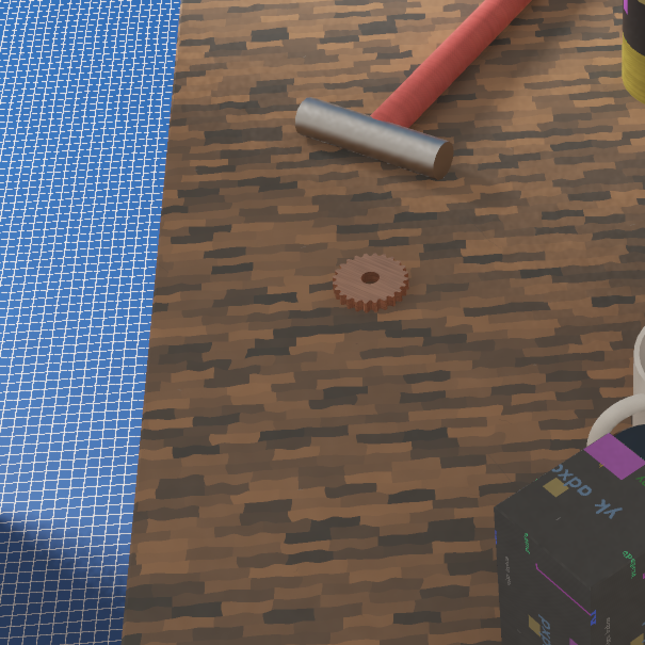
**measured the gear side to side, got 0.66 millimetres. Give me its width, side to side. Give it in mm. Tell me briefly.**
That 0.66 millimetres doesn't fit this picture. I'd estimate 48 millimetres.

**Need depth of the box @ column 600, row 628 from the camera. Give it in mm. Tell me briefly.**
I'd estimate 843 millimetres.

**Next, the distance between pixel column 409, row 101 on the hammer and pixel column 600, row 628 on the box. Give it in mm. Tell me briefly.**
Around 596 millimetres, point to point.

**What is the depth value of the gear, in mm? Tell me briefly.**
Looks like 1225 millimetres.

